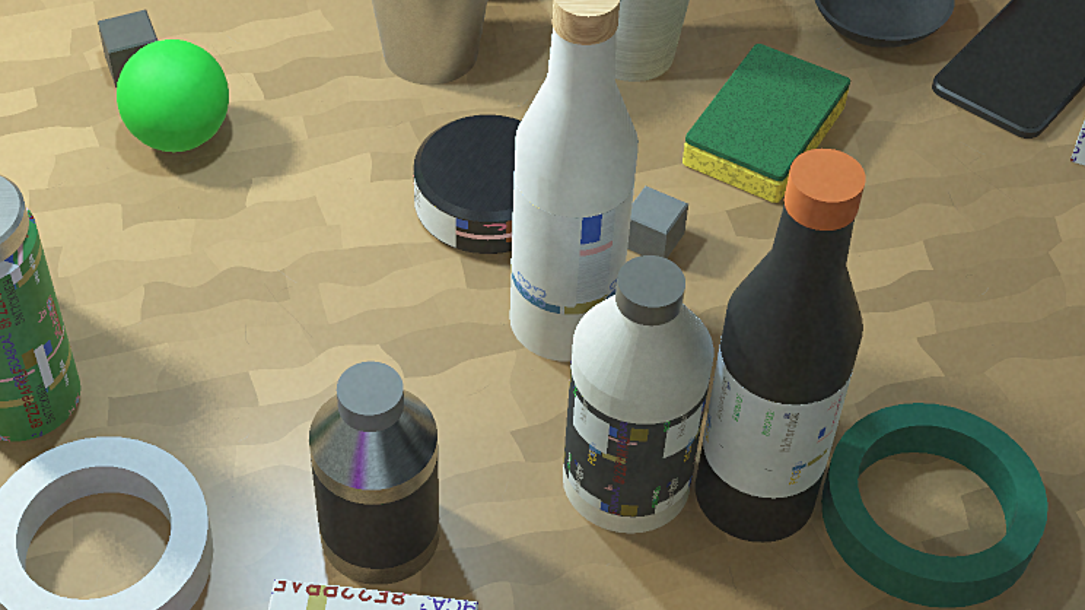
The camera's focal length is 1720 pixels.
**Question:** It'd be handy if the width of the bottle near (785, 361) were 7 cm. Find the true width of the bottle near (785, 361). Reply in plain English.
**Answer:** Around 6 cm across.

